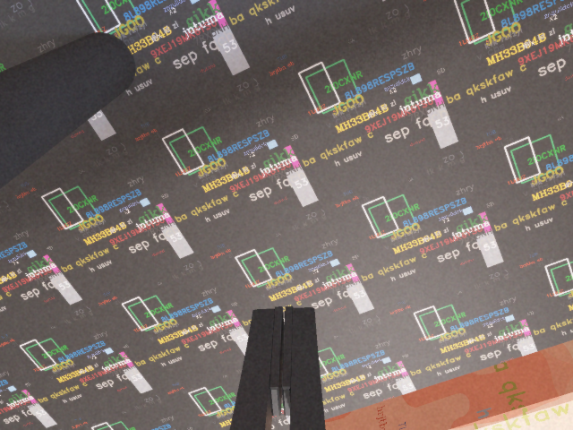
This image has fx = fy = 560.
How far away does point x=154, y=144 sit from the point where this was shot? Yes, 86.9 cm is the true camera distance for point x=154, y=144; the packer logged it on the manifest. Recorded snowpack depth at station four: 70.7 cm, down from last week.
86.9 cm
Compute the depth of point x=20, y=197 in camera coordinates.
92.5 cm
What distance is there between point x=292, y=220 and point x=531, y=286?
42.7 cm
